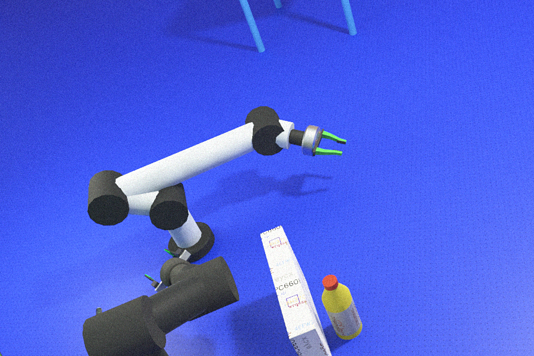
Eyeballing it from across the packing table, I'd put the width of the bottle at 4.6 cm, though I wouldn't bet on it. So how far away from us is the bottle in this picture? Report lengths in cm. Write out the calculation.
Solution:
Physical size ≈ 5.6 cm
Endpoints: (327, 312), (353, 301)
Apparent size = sqrt((353 - 327)^2 + (312 - 301)^2) = 28 px
Focal length ≈ 580 px
Depth = focal length * physical size / apparent size = 580 * 5.6 / 28 = 116.0 cm
